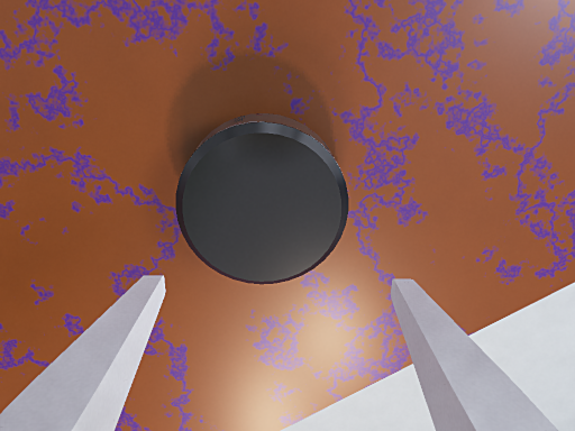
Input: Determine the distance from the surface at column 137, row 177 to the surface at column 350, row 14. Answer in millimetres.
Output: Straight line: 139 mm.
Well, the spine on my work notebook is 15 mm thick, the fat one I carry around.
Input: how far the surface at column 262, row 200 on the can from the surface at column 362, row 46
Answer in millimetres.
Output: Estimated: 92 mm.
